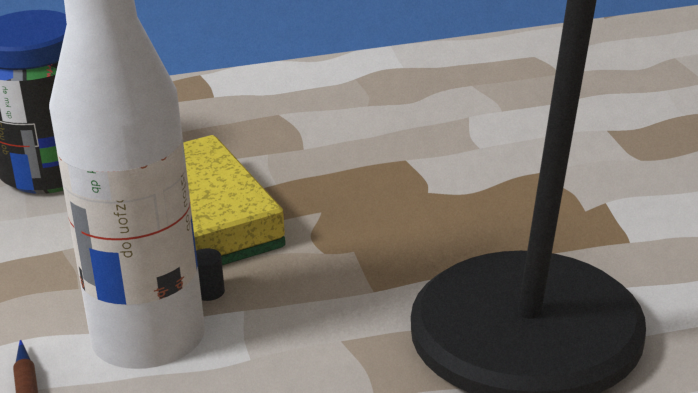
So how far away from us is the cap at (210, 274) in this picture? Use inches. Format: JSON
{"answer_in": 26.6}
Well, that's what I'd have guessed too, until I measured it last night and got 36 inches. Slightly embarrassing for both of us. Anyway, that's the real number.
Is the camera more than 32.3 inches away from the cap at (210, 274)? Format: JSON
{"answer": true}
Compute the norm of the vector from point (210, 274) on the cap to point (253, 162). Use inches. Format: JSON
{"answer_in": 8.3}
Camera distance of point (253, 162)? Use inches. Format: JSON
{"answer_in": 43.6}
